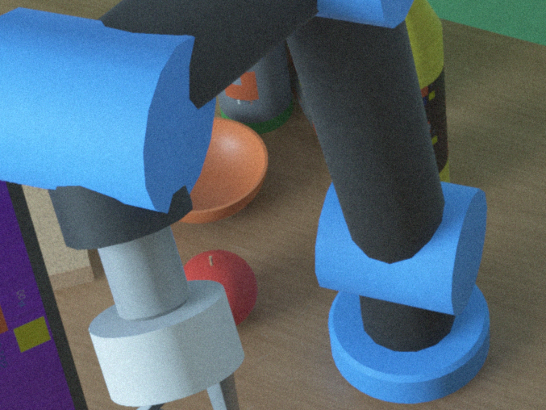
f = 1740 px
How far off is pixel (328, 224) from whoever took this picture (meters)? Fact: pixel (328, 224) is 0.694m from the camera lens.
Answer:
0.694m
